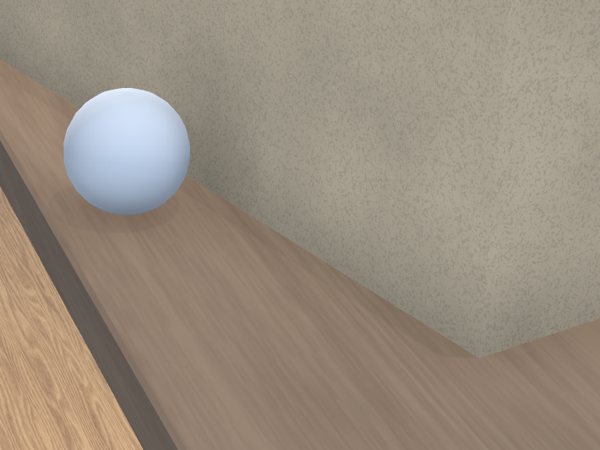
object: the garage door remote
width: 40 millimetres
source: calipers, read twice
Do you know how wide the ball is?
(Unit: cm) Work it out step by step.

Distance ~ 82.1 cm
Edges: (63, 151), (189, 151)
Size in the image = 189 - 63 = 126 px
Focal length ~ 1860 px
True size = distance * size in the image / focal length = 82.1 * 126 / 1860 = 5.6 cm
